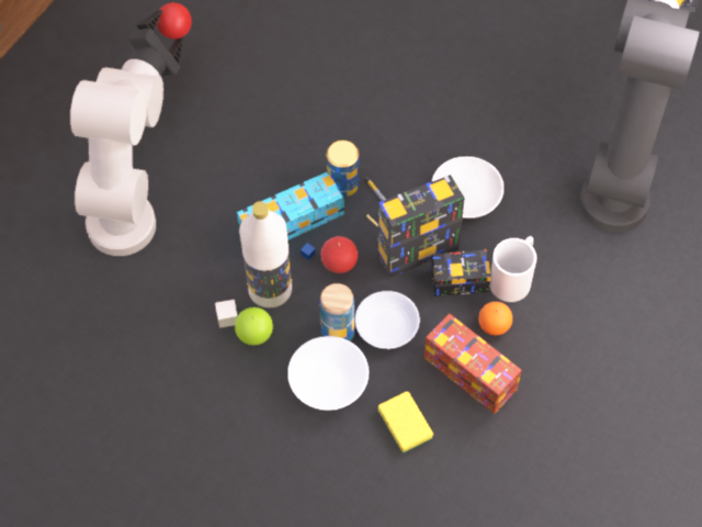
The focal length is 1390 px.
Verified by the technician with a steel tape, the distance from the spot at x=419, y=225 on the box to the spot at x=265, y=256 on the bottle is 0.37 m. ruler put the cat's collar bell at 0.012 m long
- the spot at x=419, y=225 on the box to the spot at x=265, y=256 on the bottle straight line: 0.37 m.
